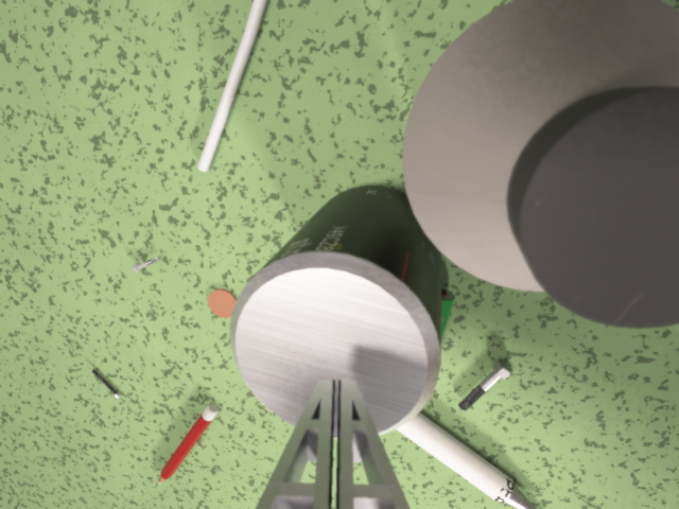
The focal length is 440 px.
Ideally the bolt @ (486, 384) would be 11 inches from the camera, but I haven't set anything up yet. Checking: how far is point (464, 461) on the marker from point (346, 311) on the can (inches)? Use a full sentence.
The 3D distance between point (464, 461) on the marker and point (346, 311) on the can comes to 7.2 inches.
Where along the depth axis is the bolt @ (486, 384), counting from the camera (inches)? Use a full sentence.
Along the camera's viewing axis, the bolt @ (486, 384) is 10.1 inches out.
